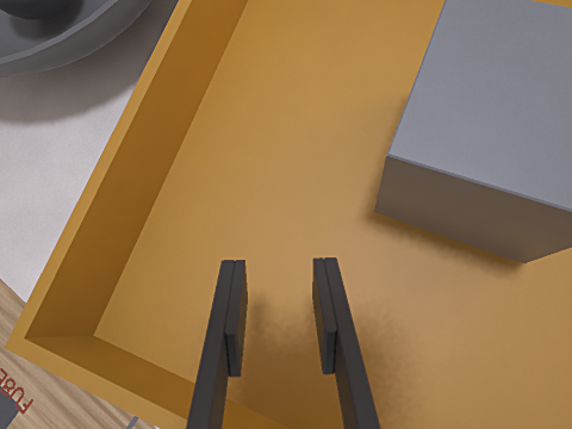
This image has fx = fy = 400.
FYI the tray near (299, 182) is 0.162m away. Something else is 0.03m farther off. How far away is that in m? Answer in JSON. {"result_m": 0.192}
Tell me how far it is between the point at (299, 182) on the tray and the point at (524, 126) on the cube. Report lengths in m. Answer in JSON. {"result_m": 0.084}
